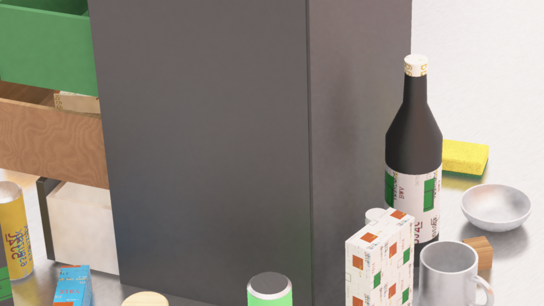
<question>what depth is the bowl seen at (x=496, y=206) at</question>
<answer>191 cm.</answer>
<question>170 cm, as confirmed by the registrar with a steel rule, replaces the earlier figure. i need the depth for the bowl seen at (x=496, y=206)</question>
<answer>170 cm.</answer>
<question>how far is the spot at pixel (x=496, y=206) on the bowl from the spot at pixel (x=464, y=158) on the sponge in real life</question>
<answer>10 cm.</answer>
